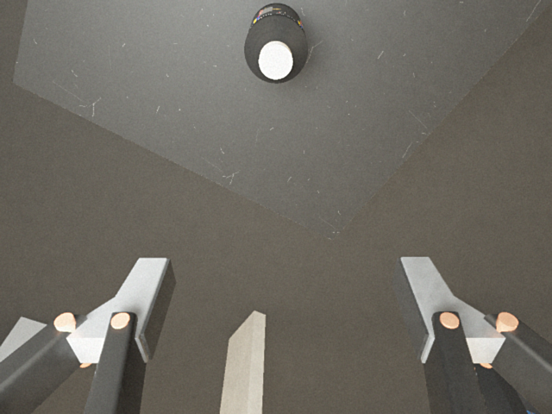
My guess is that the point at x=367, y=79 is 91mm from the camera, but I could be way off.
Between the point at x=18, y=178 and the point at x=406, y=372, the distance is 2014mm.
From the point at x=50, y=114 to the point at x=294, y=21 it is 1089mm.
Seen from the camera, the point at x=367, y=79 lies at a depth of 477mm.
